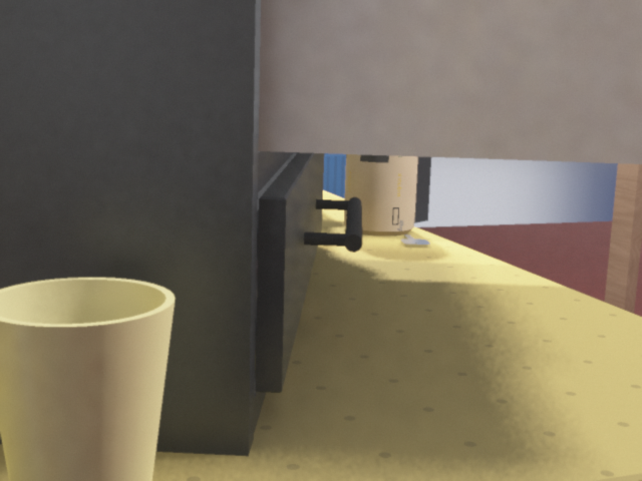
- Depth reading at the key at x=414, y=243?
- 32.8 inches
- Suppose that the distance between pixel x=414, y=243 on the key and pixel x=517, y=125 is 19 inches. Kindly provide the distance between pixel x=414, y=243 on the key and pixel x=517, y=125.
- 19 inches
